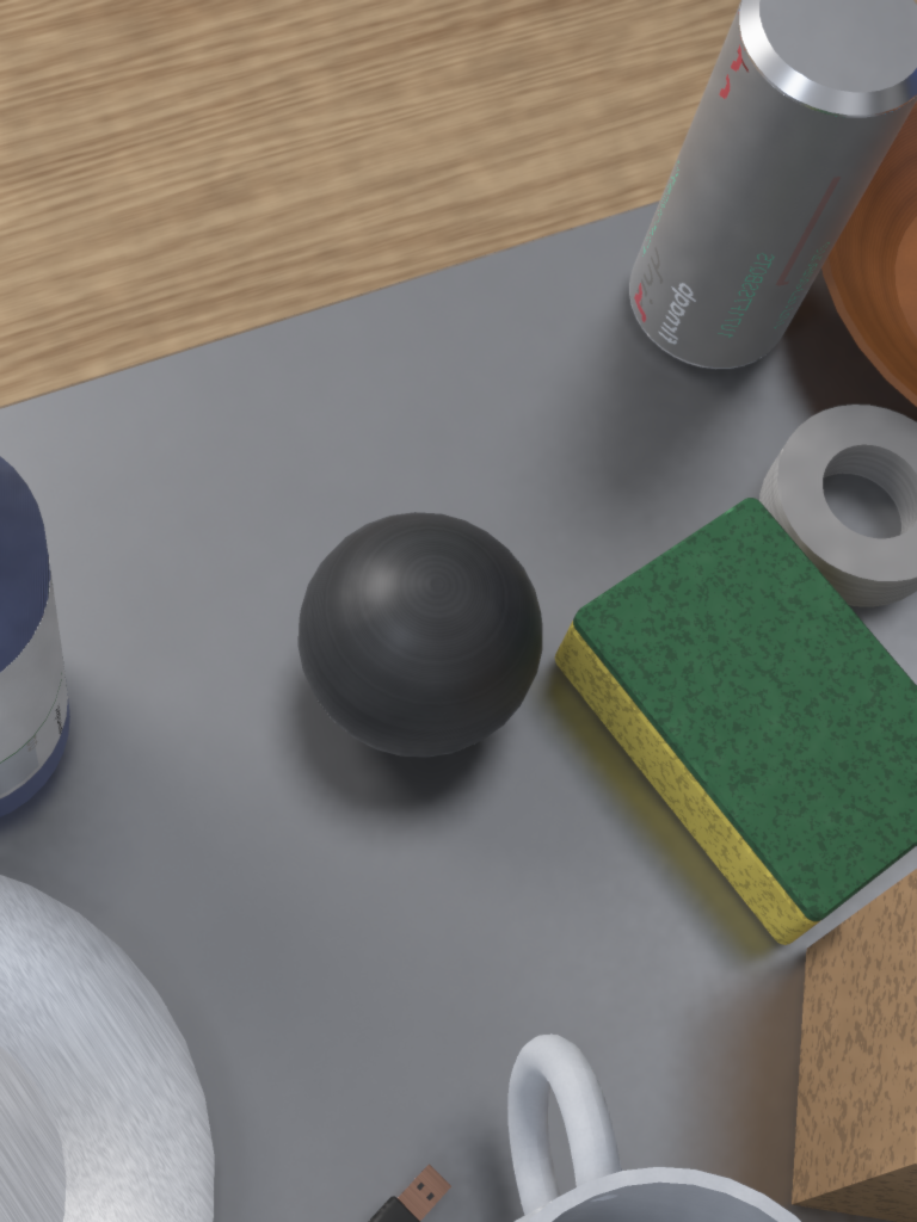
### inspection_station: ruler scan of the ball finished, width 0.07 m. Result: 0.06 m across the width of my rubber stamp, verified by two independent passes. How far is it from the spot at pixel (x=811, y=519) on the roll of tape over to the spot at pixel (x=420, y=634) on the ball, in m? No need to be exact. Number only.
0.16

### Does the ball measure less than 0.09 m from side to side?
yes

